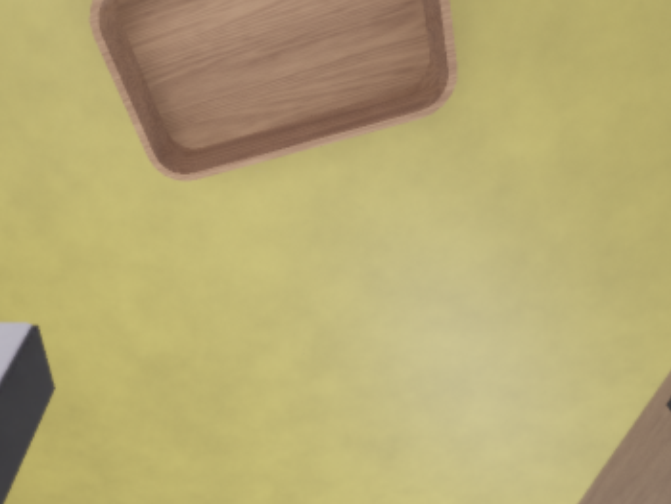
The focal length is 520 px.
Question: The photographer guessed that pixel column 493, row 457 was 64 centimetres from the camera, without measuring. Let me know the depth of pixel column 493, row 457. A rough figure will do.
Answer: 58 centimetres

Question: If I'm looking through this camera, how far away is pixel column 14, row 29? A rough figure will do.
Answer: 30 centimetres

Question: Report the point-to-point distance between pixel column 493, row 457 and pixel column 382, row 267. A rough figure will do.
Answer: 27 centimetres

